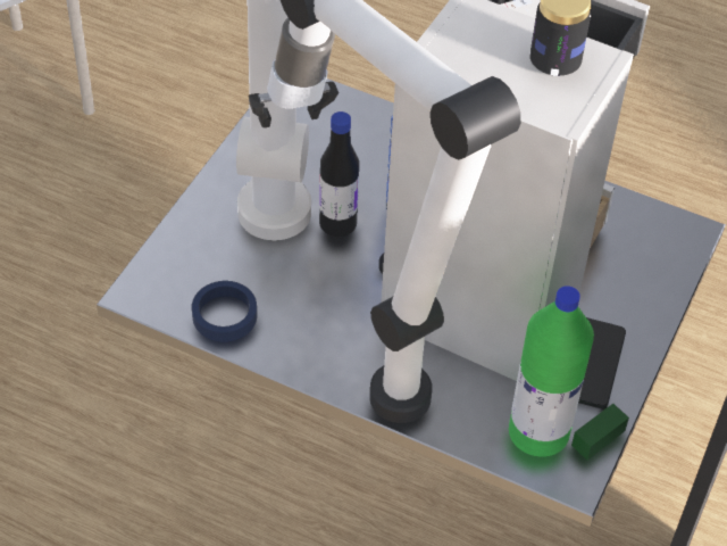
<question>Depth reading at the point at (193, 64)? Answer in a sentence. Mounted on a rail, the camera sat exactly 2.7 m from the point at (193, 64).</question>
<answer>The scene depth at the point at (193, 64) is 2.7 m.</answer>
